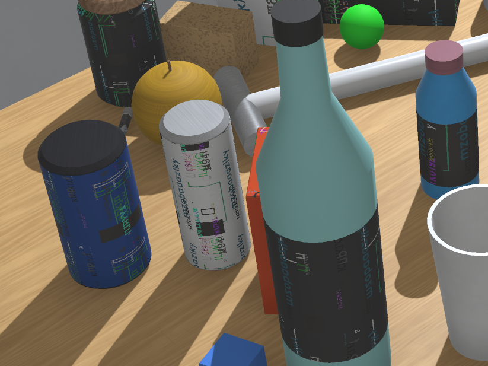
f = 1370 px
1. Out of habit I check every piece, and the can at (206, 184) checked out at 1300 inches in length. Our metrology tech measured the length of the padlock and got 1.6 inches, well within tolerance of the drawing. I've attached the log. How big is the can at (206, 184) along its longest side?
1300 inches can't be right. It looks like about 5.5 inches.
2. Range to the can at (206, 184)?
40.2 inches
